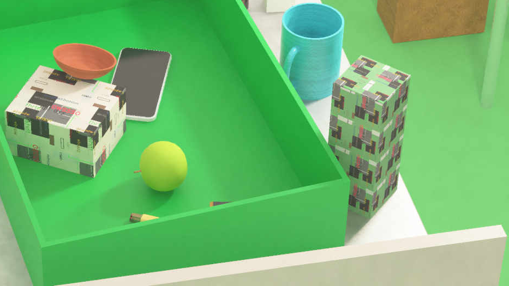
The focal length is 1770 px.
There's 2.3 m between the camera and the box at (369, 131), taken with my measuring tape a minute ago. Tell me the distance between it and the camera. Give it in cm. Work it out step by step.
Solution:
Depth = 230.0 cm (given)
No estimate is needed, so the answer is 230.0 cm.
